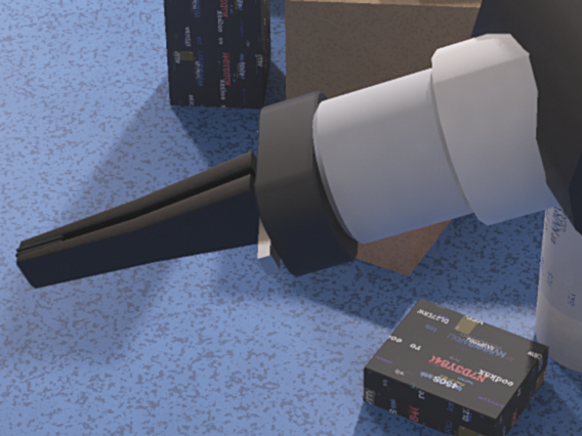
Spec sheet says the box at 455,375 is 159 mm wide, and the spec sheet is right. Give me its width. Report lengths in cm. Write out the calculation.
Physical size = 15.9 cm (given)
So the width is 15.9 cm.
